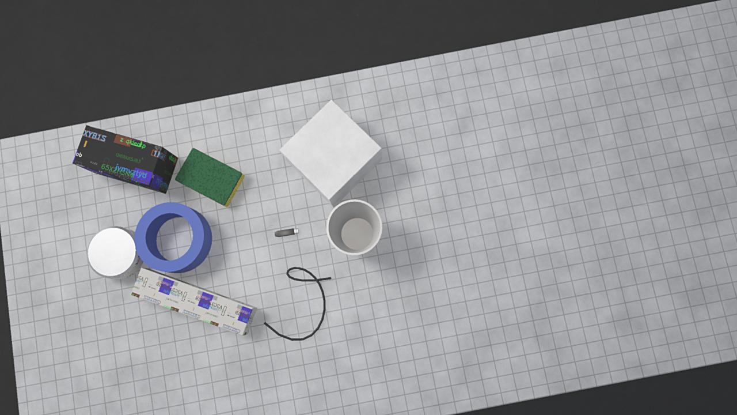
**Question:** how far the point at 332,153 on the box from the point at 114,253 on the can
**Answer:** approx. 38.8 centimeters

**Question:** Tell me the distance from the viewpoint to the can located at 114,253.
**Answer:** approx. 101.1 centimeters

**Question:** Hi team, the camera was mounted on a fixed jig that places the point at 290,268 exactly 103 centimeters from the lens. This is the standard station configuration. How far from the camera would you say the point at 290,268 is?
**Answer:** 103 centimeters

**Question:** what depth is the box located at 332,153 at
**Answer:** approx. 97.5 centimeters

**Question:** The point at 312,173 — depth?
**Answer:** approx. 97.2 centimeters

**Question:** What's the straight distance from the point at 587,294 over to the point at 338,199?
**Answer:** approx. 42.9 centimeters

